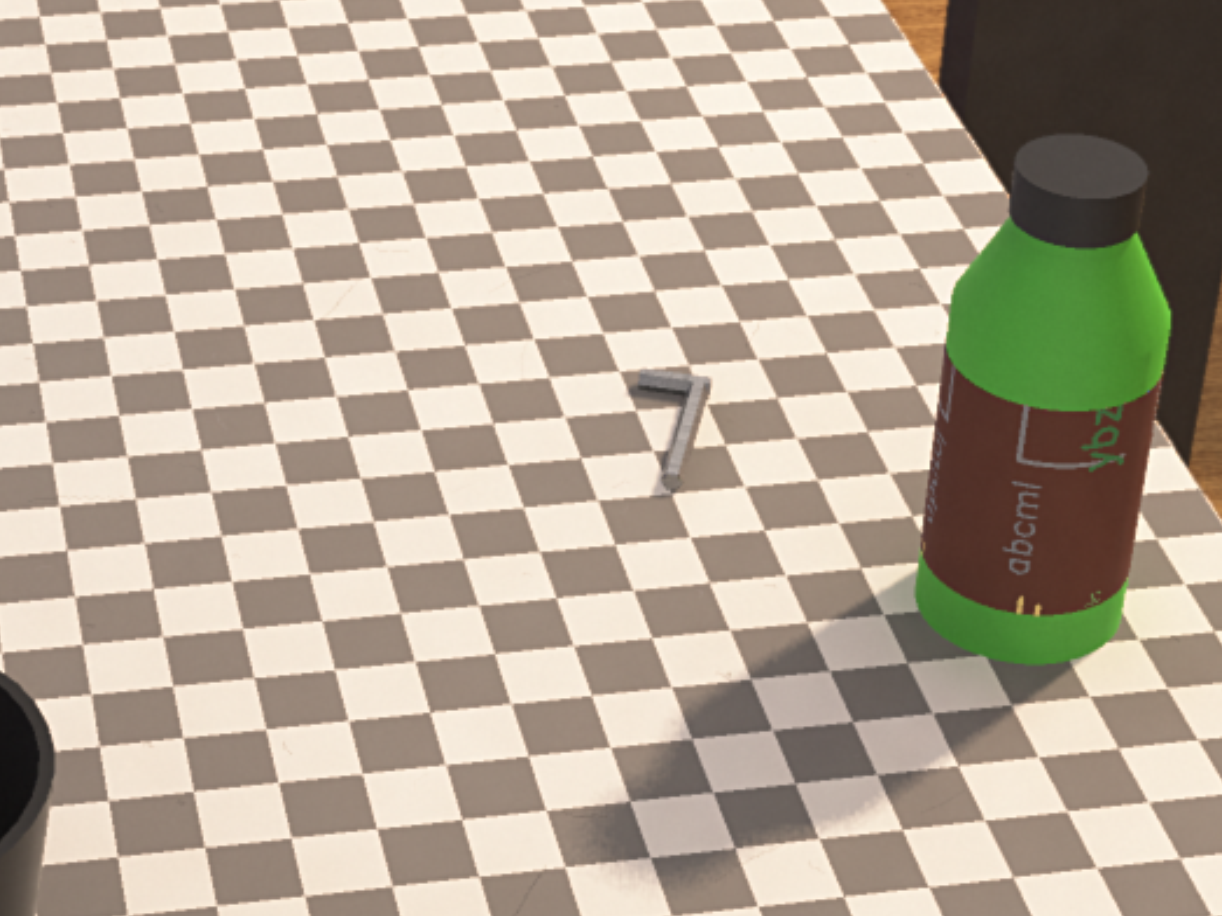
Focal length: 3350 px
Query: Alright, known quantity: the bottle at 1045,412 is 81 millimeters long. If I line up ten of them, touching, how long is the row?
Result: 810 millimeters
